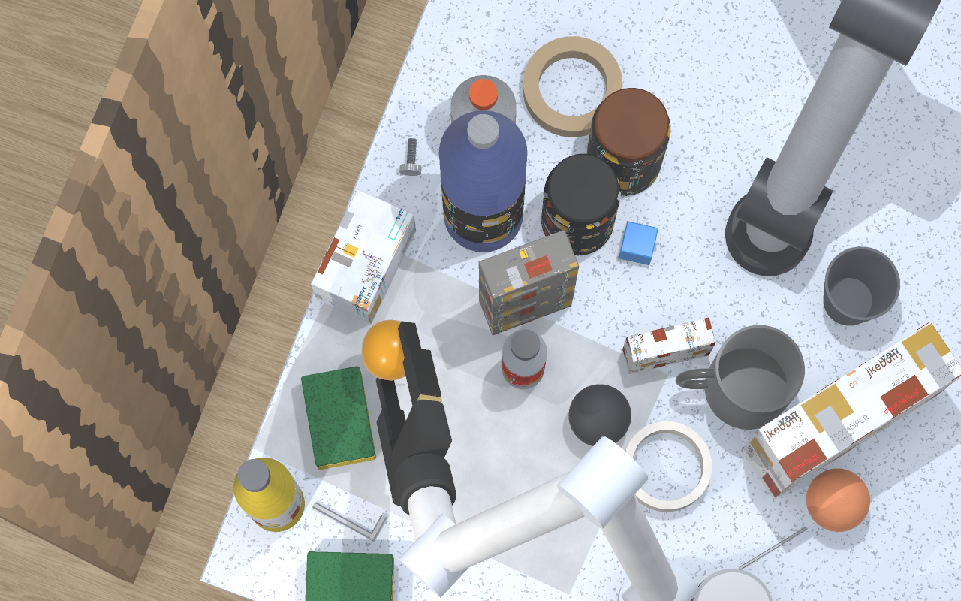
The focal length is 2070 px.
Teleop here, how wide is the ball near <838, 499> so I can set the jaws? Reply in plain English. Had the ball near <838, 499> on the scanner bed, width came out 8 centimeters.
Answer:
The true width of the ball near <838, 499> is 8 centimeters.
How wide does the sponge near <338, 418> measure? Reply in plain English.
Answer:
For the sponge near <338, 418>, the width is 8 centimeters.
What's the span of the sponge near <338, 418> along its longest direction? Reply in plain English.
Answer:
The true length of the sponge near <338, 418>, not its pixel size, is 12 centimeters.
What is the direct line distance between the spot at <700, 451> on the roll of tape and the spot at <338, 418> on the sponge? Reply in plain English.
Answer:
As the crow flies, the spot at <700, 451> on the roll of tape to the spot at <338, 418> on the sponge is 47 centimeters.
